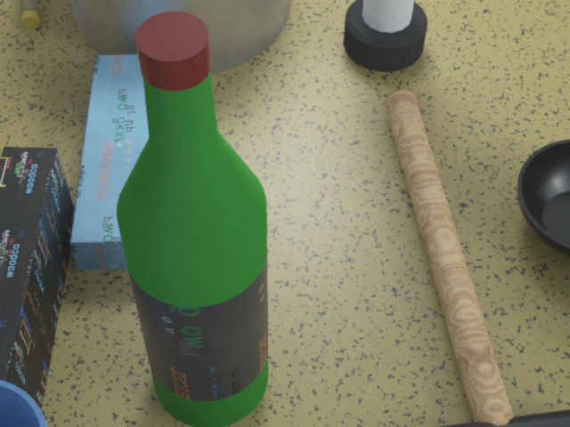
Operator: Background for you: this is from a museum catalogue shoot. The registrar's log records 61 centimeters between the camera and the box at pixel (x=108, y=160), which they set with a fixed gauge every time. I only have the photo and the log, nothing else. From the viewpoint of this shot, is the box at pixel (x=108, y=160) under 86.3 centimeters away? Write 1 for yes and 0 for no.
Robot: 1
